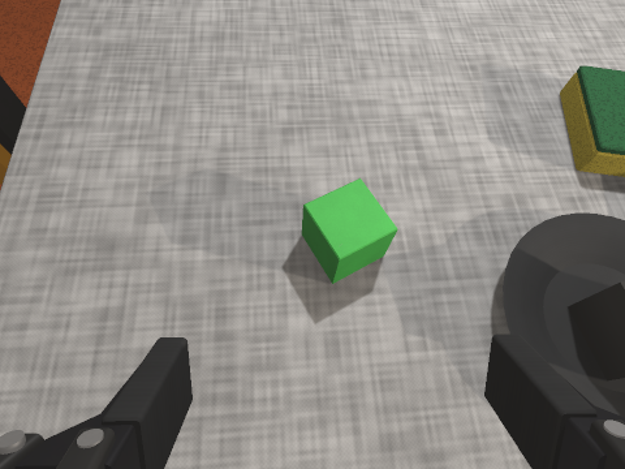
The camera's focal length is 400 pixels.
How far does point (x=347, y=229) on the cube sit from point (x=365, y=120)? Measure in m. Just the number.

0.134

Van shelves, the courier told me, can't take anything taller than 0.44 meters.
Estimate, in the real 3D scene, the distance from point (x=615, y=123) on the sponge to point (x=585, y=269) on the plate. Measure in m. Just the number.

0.12

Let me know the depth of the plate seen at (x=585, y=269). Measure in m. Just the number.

0.278

